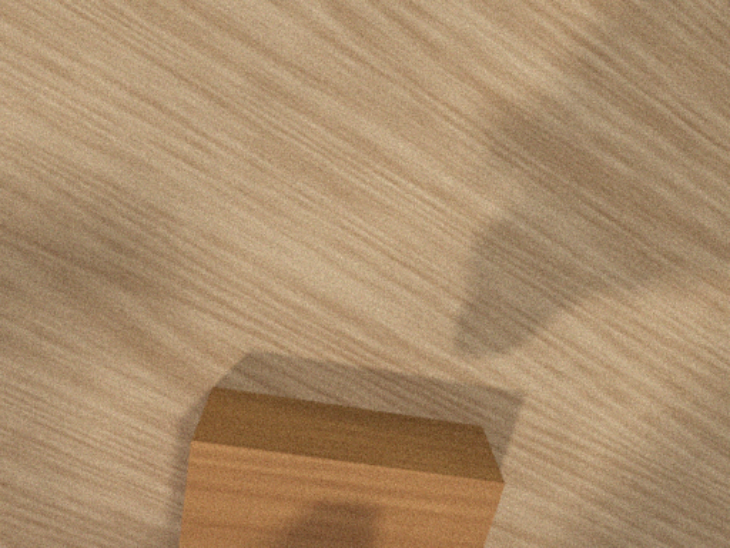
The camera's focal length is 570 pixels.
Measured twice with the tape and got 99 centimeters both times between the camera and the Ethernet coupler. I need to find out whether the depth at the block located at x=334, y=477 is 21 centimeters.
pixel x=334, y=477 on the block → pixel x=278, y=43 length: 11.8 centimeters.
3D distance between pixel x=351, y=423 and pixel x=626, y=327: 9.1 centimeters.
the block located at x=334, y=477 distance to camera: 15.9 centimeters.
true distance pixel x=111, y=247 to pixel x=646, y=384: 17.2 centimeters.
